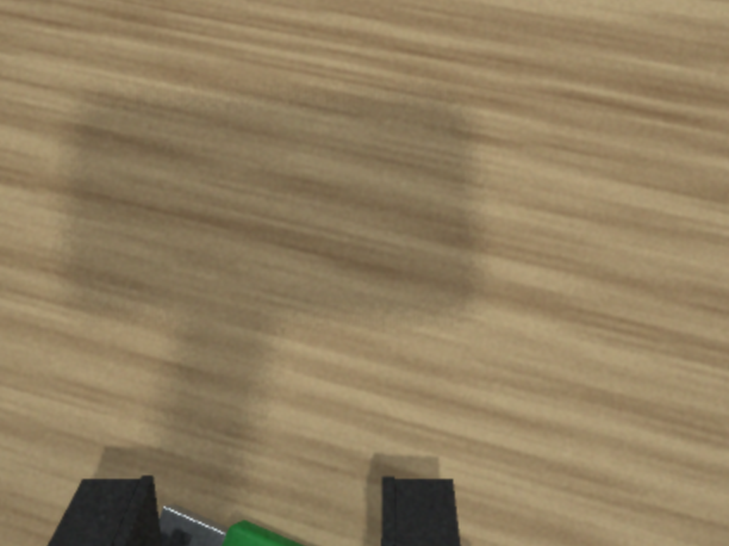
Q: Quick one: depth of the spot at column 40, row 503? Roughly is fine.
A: approx. 15 centimetres
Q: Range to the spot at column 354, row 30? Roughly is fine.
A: approx. 16 centimetres
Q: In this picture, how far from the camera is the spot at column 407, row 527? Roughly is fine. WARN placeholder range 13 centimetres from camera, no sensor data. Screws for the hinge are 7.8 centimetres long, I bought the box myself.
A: approx. 12 centimetres
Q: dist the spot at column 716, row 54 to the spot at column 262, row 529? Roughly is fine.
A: approx. 11 centimetres
